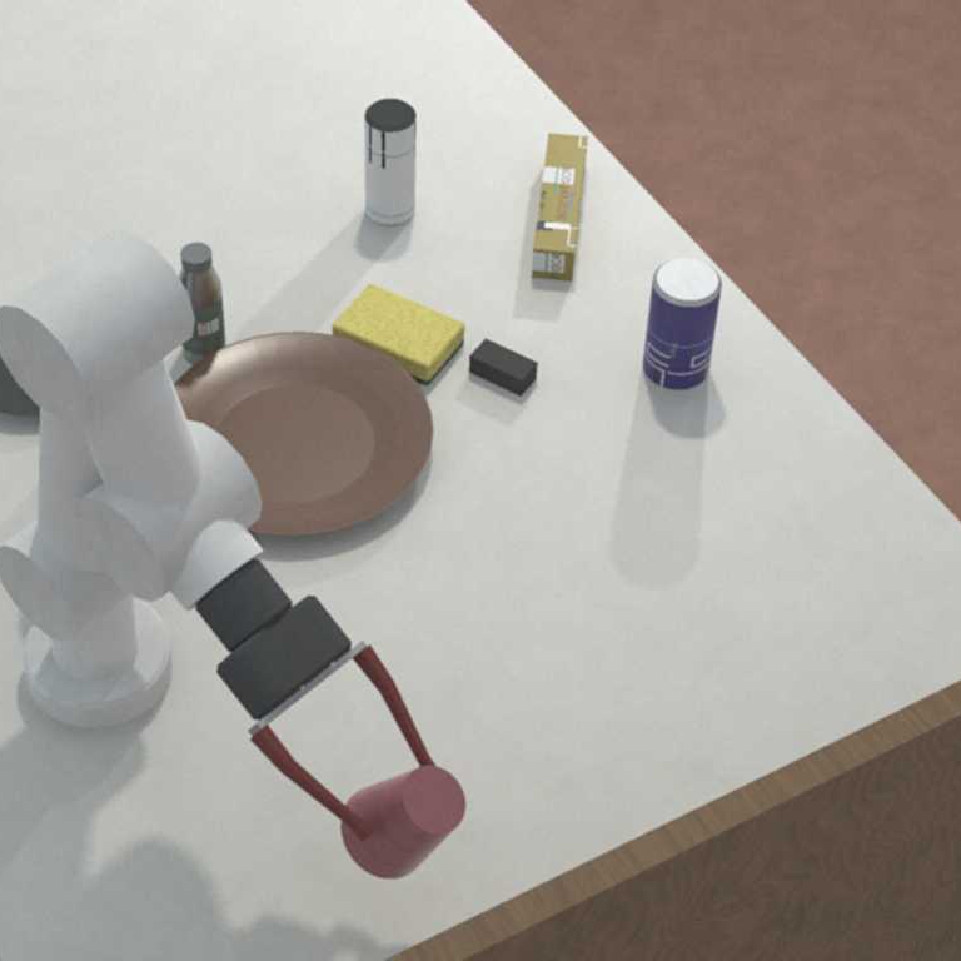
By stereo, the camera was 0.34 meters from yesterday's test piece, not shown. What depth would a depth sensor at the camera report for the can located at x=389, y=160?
2.3 meters.
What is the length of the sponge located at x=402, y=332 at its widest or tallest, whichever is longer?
0.12 meters.
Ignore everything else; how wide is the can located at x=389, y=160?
0.05 meters.
